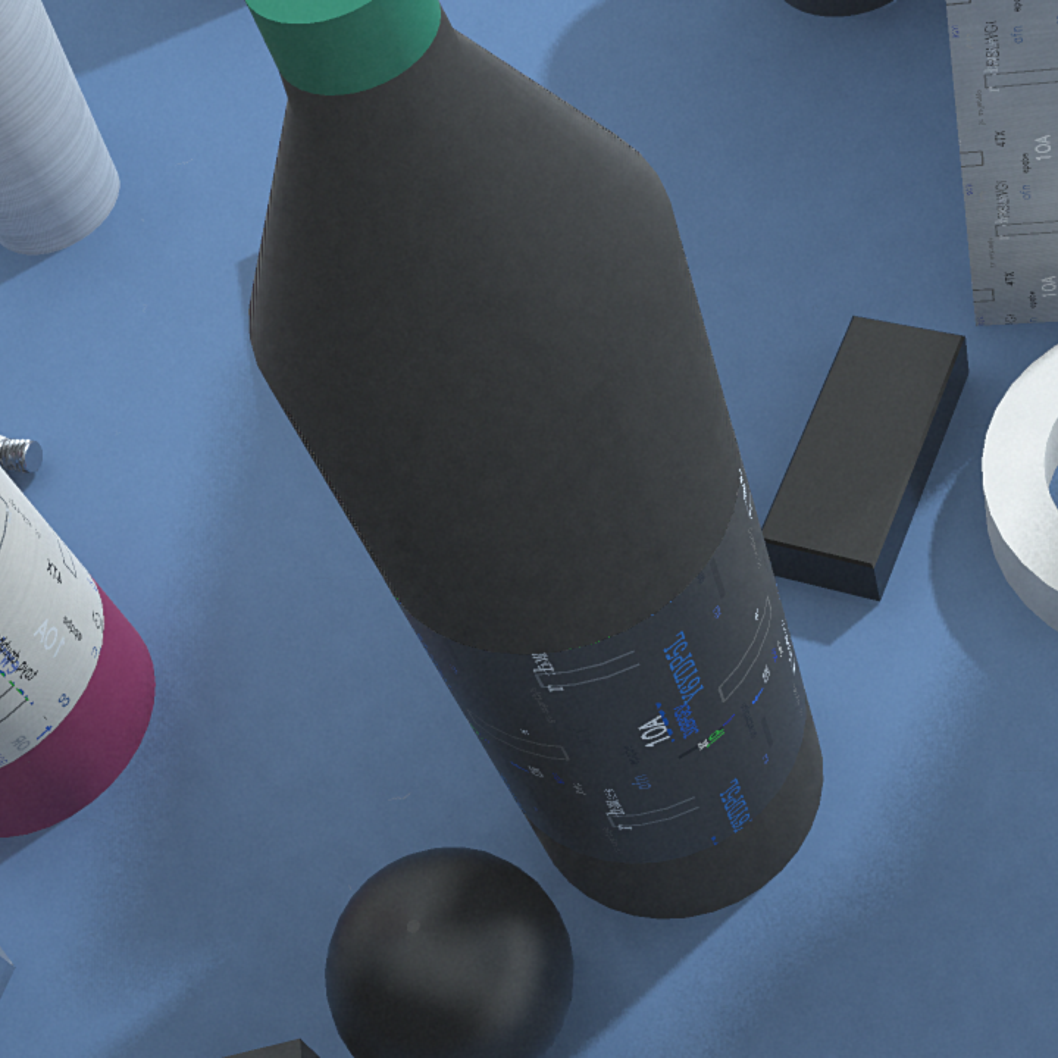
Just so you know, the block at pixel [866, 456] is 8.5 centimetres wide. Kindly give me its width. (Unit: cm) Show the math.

Real span ≈ 8.5 cm (from the question)
No estimate is needed, so the answer is 8.5 cm.
